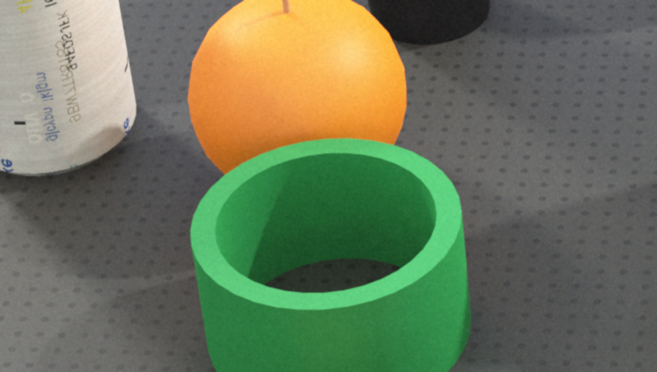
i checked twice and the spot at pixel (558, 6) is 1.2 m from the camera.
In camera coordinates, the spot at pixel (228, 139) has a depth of 1.08 m.
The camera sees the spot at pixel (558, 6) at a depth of 1.2 m.
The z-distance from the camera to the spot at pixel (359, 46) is 1.079 m.
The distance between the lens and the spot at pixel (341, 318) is 0.994 m.
